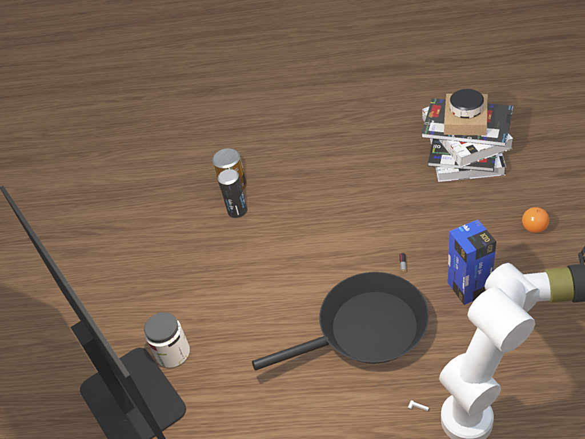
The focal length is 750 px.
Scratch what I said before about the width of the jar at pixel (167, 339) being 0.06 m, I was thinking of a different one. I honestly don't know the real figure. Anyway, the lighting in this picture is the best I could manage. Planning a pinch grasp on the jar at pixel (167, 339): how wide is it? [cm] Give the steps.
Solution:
Distance ≈ 162.0 cm
Opposite edges: (150, 347), (183, 331)
Size in pixels = √((183 − 150)² + (347 − 331)²) = 37 px
Physical size = distance × size in pixels ÷ focal length = 162.0 × 37 ÷ 750 = 8.0 cm
